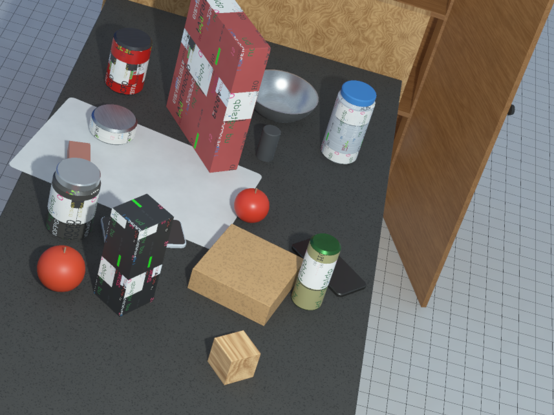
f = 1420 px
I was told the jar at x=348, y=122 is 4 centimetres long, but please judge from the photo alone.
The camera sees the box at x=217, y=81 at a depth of 254 centimetres.
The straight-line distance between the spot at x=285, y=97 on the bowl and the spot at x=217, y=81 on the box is 33 centimetres.
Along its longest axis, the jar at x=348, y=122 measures 16 centimetres.
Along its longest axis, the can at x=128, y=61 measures 13 centimetres.
